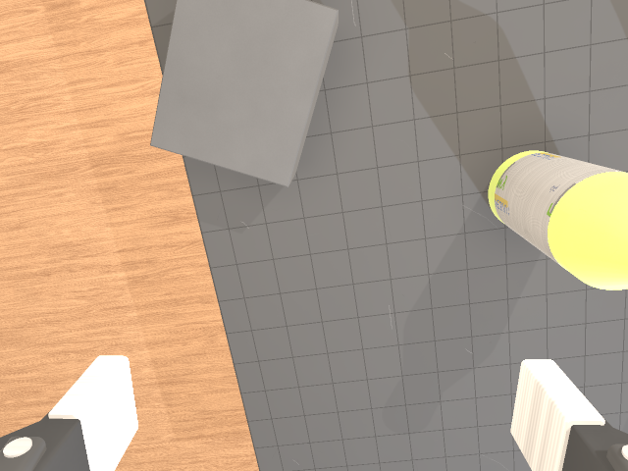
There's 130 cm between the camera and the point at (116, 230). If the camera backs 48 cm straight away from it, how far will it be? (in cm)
178

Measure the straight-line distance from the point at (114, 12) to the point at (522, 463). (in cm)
127.2

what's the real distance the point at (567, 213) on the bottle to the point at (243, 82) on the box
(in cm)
20.6

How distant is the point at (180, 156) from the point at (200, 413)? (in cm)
85.5

